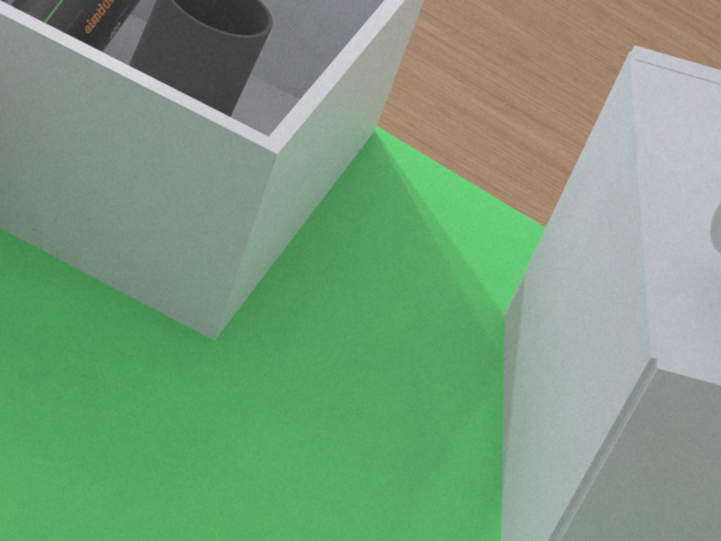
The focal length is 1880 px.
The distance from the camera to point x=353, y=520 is 120.9cm.
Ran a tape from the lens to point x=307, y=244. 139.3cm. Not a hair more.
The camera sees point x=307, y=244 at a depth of 139.3cm.
